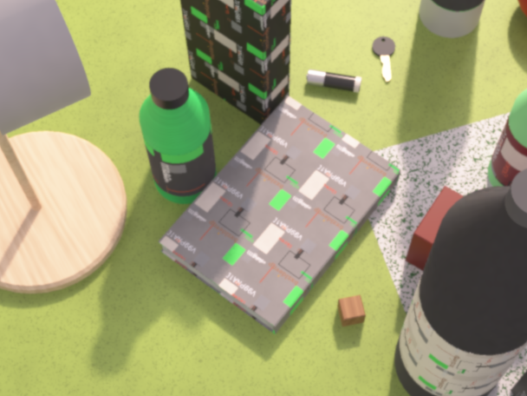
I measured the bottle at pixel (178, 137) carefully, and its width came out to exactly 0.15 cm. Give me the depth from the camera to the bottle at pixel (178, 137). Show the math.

0.15 cm can't be right, so I'll go by the picture.
True size ≈ 5.5 cm
Edges: (144, 143), (211, 127)
Size in the image = √((211 - 144)² + (143 - 127)²) = 69 px
Focal length ≈ 970 px
Depth = focal length × true size / size in the image = 970 × 5.5 / 69 = 77.3 cm
